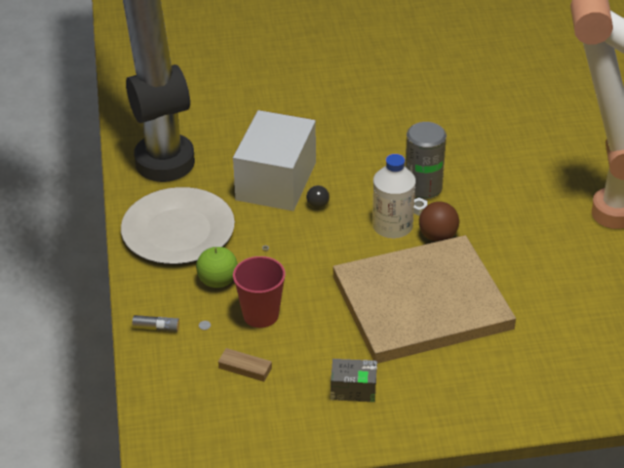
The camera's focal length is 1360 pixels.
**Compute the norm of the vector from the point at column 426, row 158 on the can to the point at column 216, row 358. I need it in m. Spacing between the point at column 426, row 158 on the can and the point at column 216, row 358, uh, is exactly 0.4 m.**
0.4 m

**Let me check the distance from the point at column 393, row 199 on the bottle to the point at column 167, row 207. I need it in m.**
roughly 0.31 m

